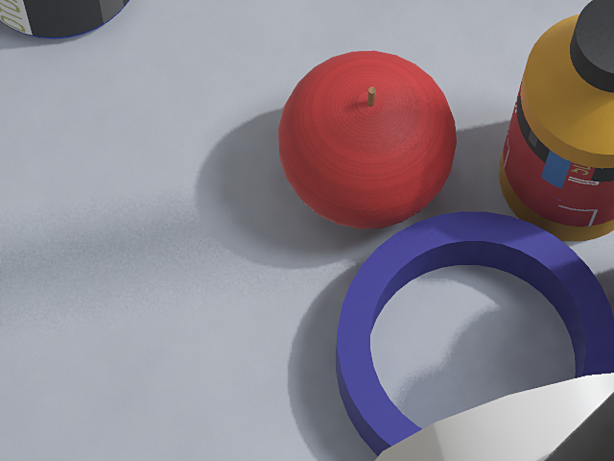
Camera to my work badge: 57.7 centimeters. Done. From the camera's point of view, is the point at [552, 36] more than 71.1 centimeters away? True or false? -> False
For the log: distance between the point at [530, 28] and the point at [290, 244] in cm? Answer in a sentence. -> The straight-line distance between the point at [530, 28] and the point at [290, 244] is 13.1 centimeters.
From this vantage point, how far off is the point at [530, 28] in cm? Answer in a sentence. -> The point at [530, 28] has a depth from the camera of 70.9 centimeters.
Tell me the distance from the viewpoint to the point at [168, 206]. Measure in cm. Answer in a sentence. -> The camera sees the point at [168, 206] at a depth of 67.8 centimeters.
